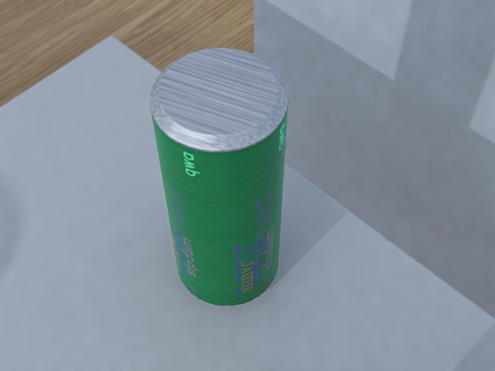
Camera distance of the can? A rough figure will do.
27 centimetres
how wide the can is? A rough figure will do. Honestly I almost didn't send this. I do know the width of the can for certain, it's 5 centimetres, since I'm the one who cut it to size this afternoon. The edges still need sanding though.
5 centimetres
